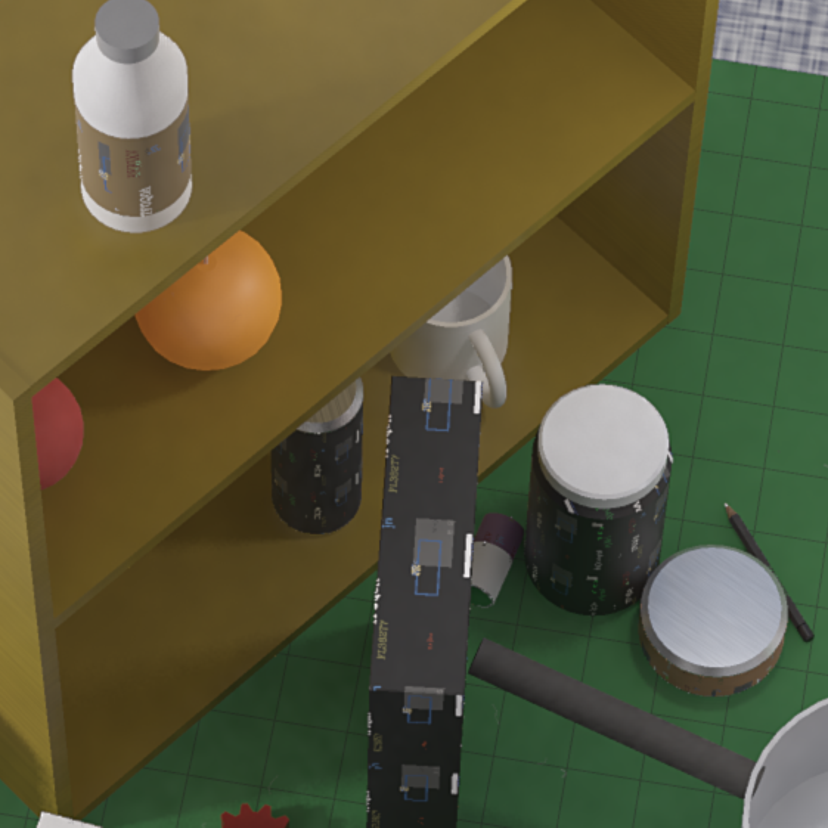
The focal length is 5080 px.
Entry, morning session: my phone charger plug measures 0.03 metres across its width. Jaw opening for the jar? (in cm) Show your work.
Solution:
Distance from the camera ~ 287.2 cm
Opposite edges: (528, 494), (666, 506)
Size in pixels = sqrt((666 - 528)**2 + (506 - 494)**2) = 139 px
Real size = distance from the camera * size in pixels / focal length = 287.2 * 139 / 5080 = 7.9 cm
